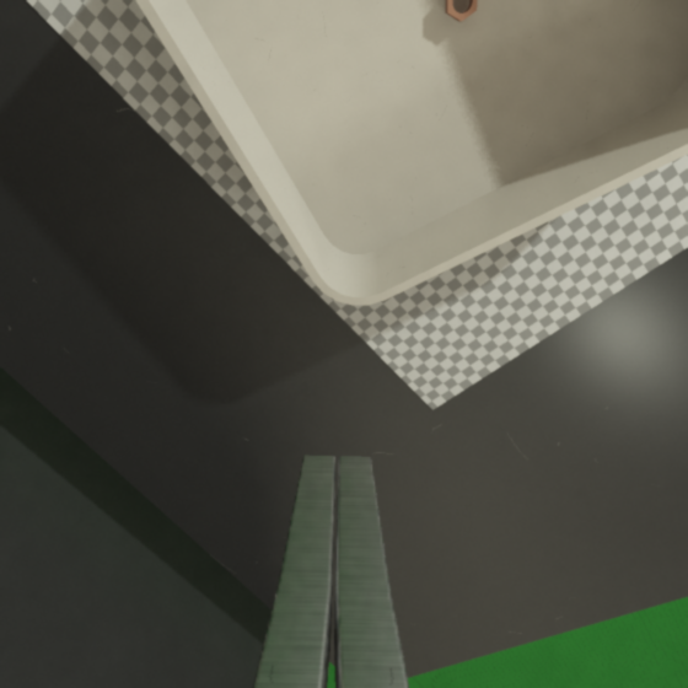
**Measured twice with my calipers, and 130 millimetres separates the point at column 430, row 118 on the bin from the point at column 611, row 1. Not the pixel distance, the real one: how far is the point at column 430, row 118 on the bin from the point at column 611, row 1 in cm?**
13 cm

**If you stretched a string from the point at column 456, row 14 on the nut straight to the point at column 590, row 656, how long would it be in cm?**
236.4 cm

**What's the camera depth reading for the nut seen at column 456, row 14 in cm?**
32.6 cm

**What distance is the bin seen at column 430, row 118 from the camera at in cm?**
36.7 cm

